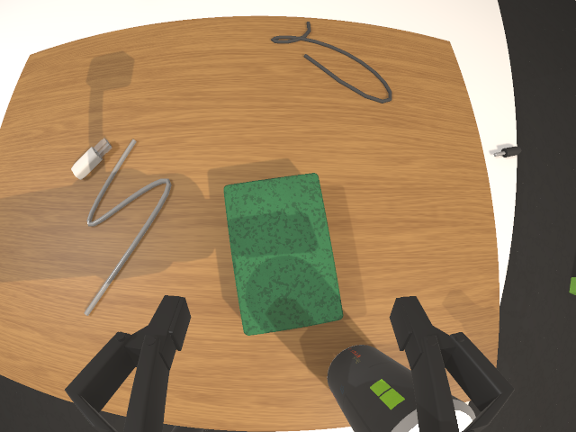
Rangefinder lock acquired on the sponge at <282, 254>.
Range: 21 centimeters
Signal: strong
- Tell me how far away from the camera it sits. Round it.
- 21 centimeters
